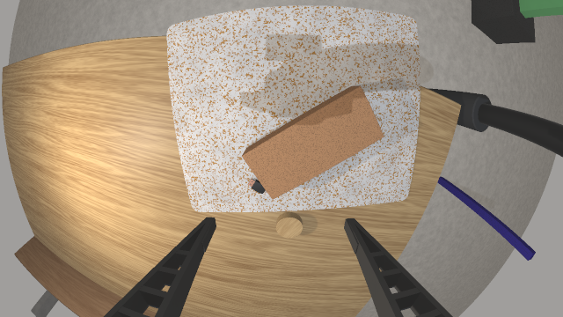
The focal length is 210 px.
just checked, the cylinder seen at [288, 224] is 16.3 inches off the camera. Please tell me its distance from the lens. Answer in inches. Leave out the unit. 16.3
